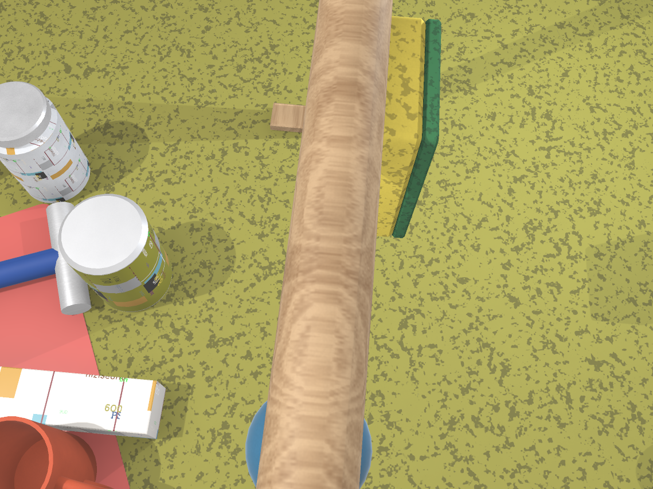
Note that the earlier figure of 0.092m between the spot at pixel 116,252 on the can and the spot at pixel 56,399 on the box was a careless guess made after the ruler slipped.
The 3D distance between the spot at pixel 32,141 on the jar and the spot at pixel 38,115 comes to 0.023m.
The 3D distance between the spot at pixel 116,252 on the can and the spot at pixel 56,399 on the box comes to 0.139m.
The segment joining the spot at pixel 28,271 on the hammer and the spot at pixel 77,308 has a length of 0.059m.
